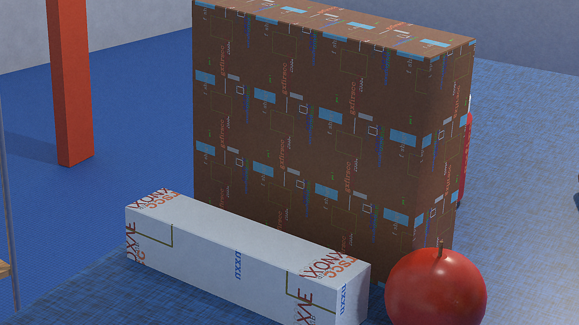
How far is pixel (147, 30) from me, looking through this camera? About 4.345 m.
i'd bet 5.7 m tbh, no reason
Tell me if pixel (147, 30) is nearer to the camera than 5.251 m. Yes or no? Yes.
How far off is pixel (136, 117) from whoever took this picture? About 3.451 m.
